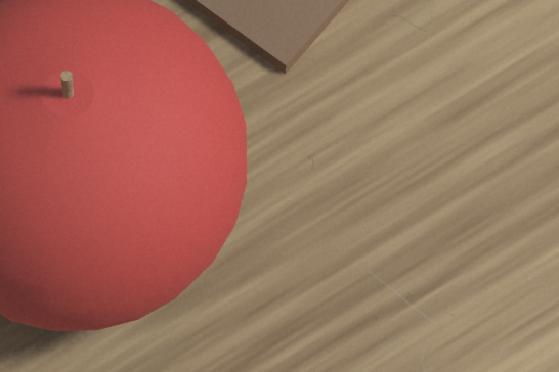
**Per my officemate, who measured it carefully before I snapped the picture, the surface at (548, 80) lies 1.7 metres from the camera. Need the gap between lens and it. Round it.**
1.7 metres.

